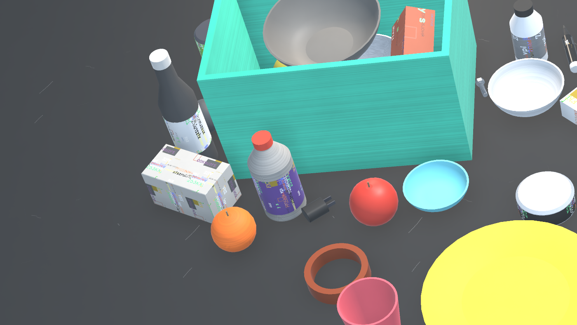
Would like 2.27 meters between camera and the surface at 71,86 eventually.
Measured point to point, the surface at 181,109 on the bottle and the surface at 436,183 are 0.41 meters apart.
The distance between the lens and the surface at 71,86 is 2.64 meters.
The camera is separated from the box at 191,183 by 2.29 meters.
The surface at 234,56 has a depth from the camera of 2.4 meters.
